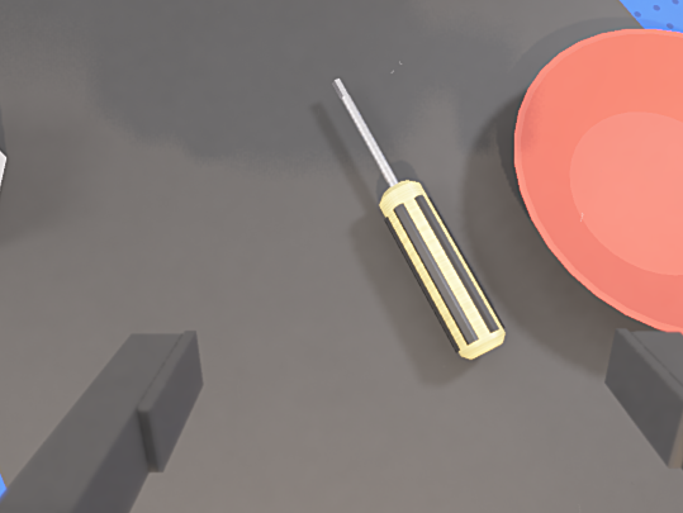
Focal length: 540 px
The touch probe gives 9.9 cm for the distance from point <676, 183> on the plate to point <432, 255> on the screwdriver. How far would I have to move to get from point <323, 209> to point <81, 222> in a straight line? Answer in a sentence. I get 7.7 cm.
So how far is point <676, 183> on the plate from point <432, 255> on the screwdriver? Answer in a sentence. It comes to 9.9 cm.
